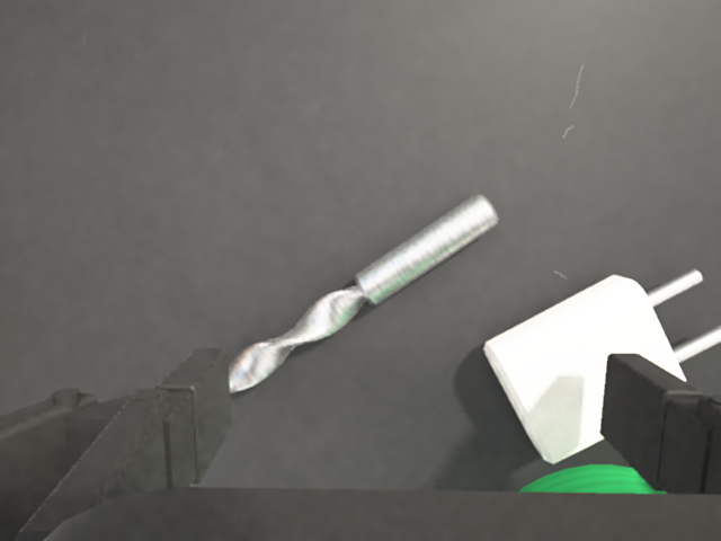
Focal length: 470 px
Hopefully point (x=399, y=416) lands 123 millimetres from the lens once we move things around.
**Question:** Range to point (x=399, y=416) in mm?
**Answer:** 147 millimetres

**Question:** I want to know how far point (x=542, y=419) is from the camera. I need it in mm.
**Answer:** 131 millimetres

